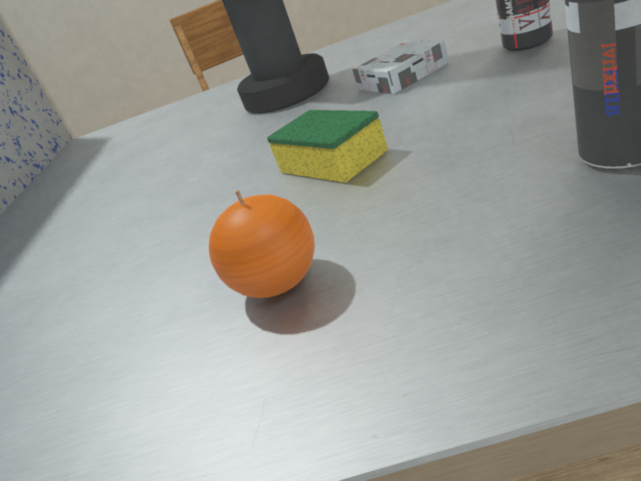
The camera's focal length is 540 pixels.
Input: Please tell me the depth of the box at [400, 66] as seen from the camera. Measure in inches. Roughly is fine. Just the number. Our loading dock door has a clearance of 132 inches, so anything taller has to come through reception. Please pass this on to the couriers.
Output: 24
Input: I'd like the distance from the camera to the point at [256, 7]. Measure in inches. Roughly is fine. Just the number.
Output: 26
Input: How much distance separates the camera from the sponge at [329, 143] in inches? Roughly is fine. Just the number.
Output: 17
